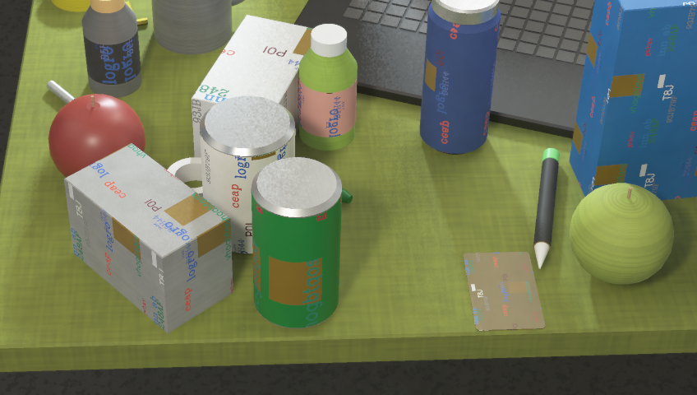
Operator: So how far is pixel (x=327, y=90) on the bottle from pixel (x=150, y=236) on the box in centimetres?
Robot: 23.9 centimetres
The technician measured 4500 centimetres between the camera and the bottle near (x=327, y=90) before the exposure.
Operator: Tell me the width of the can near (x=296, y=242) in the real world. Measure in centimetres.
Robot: 6.4 centimetres
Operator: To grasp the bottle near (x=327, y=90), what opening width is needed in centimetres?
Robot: 4.8 centimetres
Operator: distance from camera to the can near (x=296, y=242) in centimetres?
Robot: 107.2 centimetres
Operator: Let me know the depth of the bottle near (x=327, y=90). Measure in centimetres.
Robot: That 4500 centimetres doesn't fit this picture. I'd estimate 125.6 centimetres.
